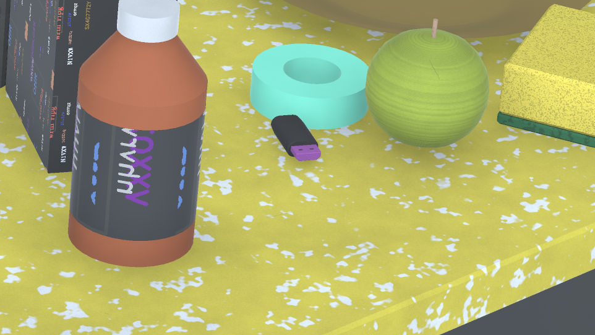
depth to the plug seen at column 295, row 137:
1.78 m
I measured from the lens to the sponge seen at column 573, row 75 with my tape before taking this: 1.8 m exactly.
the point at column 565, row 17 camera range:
1.86 m
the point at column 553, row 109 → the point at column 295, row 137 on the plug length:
0.15 m
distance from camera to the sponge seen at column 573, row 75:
1.8 m
